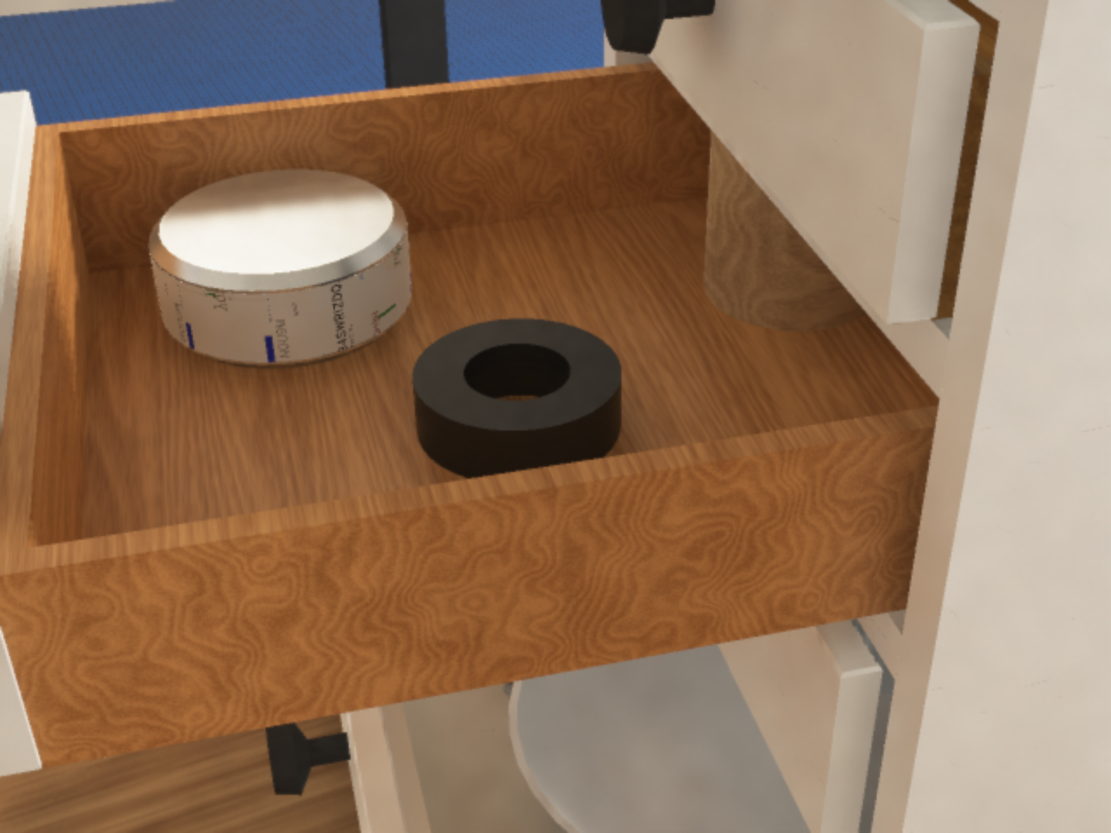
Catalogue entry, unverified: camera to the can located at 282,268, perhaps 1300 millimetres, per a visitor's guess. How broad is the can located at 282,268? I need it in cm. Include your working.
Distance ≈ 48.2 cm
Endpoints: (155, 278), (408, 259)
Apparent span = √((408 − 155)² + (278 − 259)²) = 254 px
Focal length ≈ 1480 px
Physical span = distance × apparent span ÷ focal length = 48.2 × 254 ÷ 1480 = 8.3 cm
